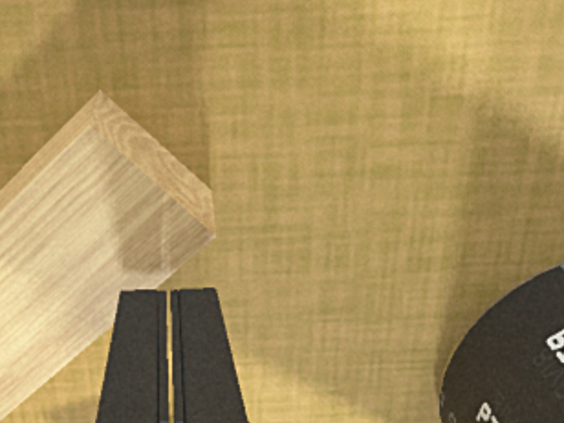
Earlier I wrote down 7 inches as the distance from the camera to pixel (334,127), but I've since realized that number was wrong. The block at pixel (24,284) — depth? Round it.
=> Around 5 inches
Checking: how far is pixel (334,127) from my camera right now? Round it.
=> Around 5 inches
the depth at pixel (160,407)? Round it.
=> Around 4 inches
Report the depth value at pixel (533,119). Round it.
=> Around 6 inches
